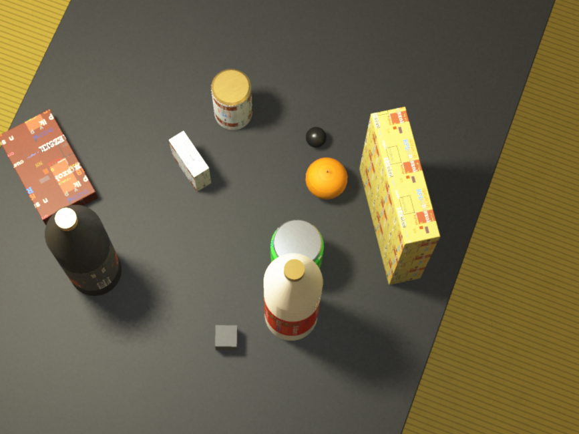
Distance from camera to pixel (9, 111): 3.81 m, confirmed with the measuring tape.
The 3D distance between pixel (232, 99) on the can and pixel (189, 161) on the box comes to 0.15 m.
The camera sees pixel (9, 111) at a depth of 3.81 m.
